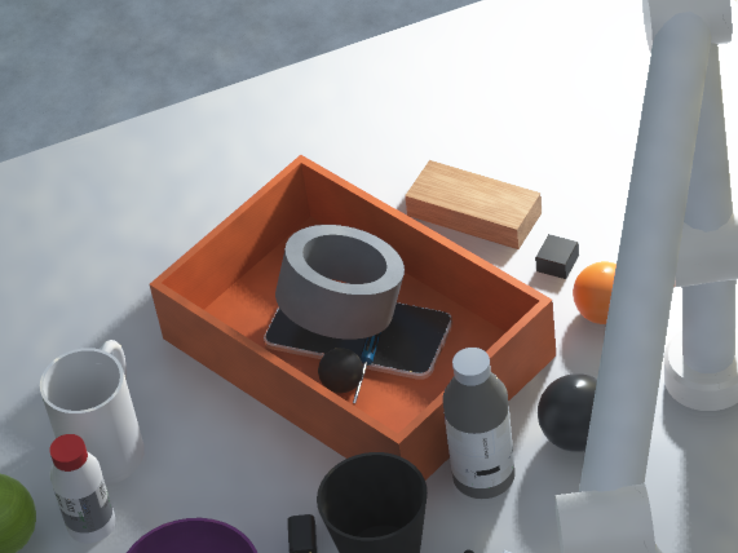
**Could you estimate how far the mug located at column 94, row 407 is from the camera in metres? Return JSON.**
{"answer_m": 2.13}

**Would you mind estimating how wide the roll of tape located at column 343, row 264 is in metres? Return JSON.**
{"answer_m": 0.1}

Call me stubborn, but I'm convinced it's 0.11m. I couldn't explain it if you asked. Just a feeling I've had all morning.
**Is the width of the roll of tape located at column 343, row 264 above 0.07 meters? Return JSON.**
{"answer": true}

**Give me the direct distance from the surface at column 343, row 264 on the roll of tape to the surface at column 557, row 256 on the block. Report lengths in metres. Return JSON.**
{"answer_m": 0.19}

